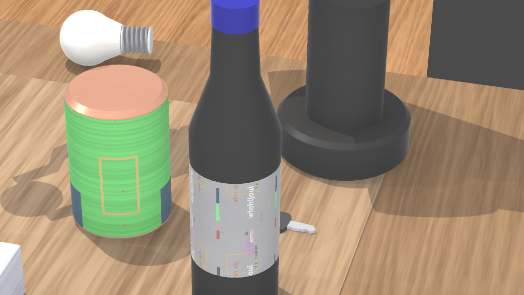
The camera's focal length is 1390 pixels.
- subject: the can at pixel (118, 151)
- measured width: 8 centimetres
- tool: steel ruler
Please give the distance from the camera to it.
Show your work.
Real size ≈ 8.0 cm (your figure)
Edge pixels: (68, 153), (170, 150)
Size in the image = √((170 - 68)² + (153 - 150)²) = 102 px
Depth = focal length × real size / size in the image = 1390 × 8.0 / 102 = 109.0 cm
